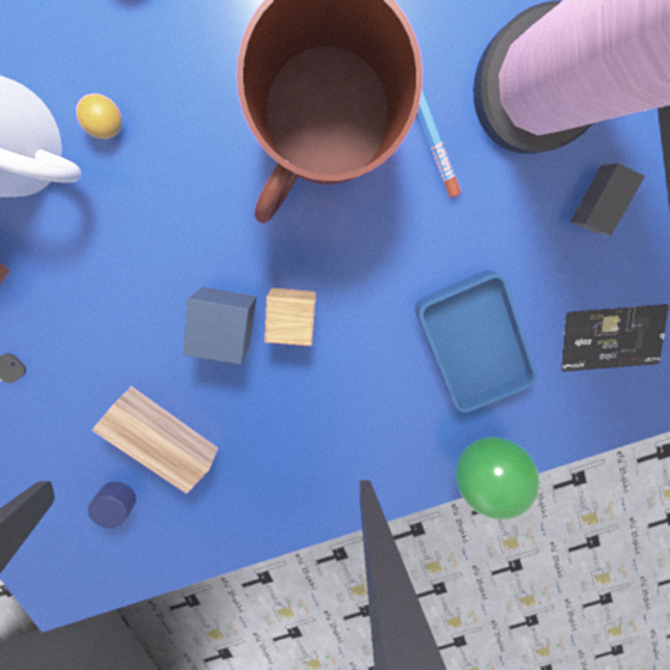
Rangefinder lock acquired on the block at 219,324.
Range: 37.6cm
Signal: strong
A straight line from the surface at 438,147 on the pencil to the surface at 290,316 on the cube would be 19.4cm long.
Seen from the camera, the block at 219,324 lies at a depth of 37.6cm.
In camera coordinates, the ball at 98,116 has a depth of 34.2cm.
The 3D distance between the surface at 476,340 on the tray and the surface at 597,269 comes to 13.3cm.
